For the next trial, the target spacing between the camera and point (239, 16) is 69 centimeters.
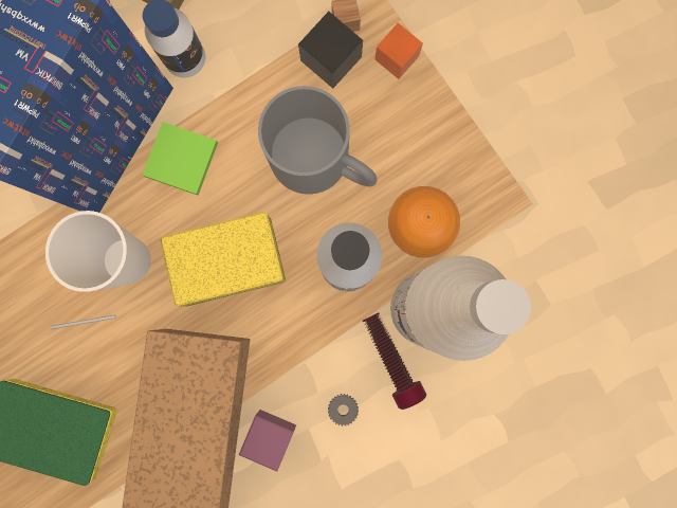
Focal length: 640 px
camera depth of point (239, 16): 68 centimeters.
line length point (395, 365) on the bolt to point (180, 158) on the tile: 30 centimeters.
